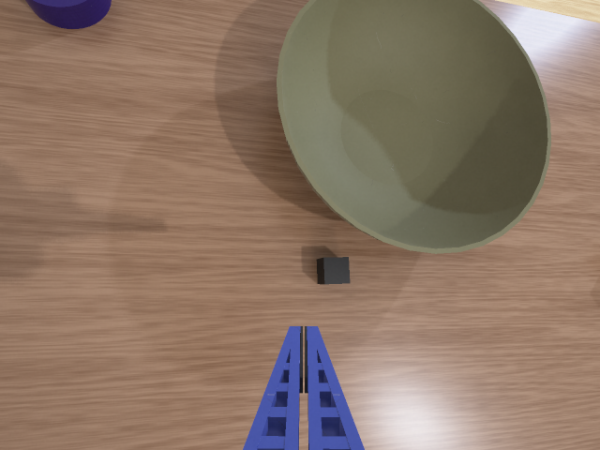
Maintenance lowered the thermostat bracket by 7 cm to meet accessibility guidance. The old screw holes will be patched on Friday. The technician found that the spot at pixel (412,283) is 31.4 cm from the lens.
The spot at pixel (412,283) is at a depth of 31.4 cm.
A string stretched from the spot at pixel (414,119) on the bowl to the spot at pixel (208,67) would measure 20.6 cm.
